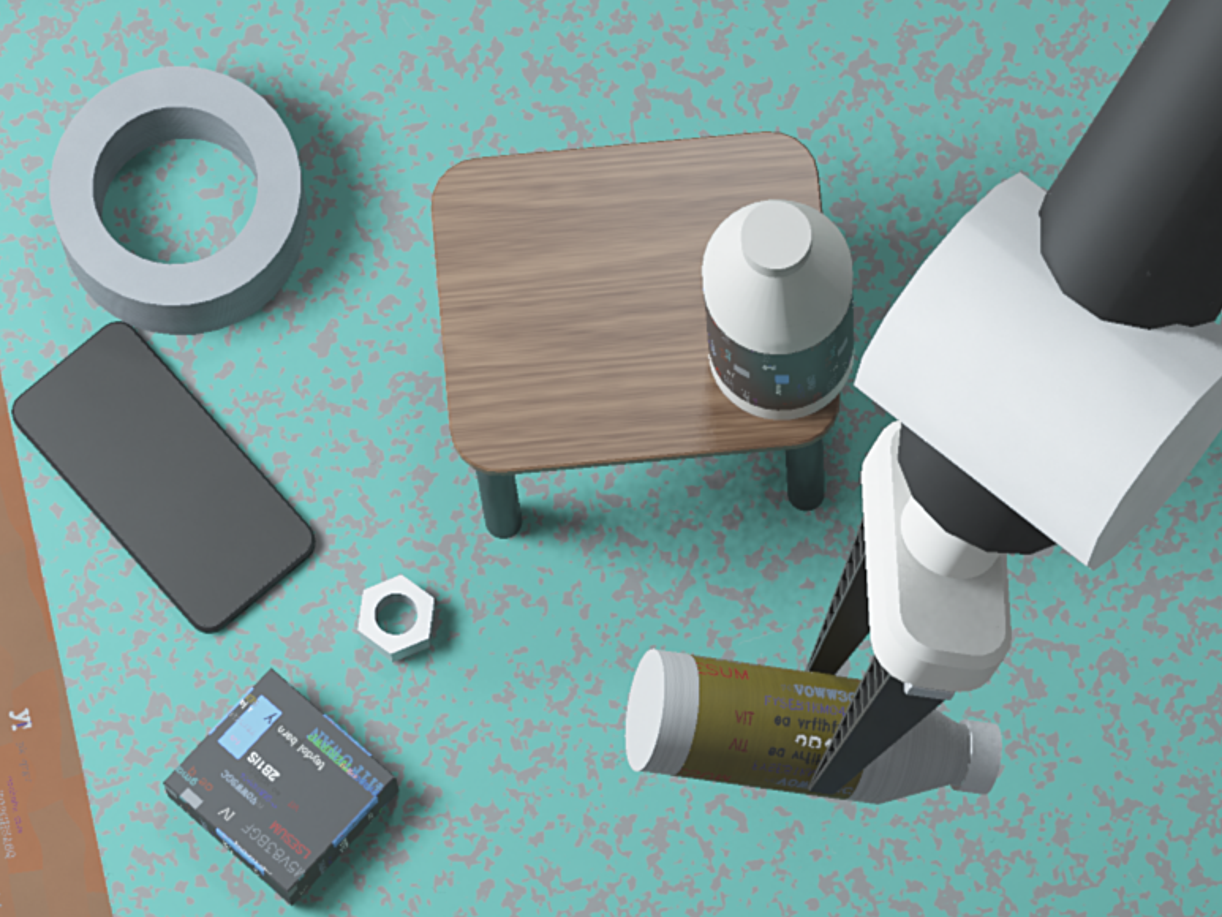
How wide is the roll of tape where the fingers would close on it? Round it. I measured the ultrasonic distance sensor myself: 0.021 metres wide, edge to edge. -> 0.1 metres
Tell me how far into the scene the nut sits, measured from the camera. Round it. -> 3.8 metres
